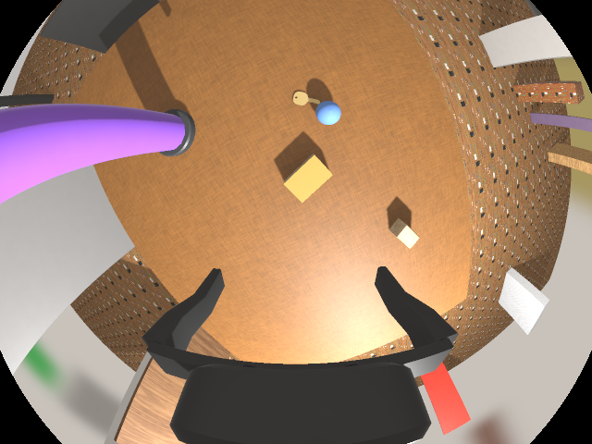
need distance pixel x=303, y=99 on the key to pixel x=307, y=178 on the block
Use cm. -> The distance is about 13.7 cm.
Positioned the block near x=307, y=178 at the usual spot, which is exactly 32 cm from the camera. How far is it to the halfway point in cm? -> That comes to 16 cm.
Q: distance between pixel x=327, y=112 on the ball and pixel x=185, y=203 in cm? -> 31.3 cm
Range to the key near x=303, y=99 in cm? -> It's 29.6 cm away.
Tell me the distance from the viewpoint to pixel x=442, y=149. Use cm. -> The camera is 32.4 cm from pixel x=442, y=149.
